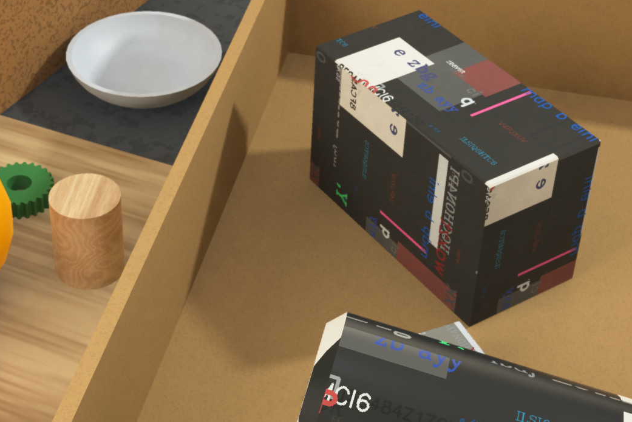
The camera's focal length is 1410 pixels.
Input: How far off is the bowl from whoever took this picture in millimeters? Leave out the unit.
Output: 800
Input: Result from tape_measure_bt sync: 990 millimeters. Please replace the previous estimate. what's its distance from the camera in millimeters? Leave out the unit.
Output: 990
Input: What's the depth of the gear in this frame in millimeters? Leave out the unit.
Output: 865
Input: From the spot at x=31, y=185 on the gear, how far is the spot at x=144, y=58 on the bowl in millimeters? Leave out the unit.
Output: 166
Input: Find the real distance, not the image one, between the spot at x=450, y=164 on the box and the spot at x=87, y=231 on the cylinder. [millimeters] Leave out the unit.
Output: 203
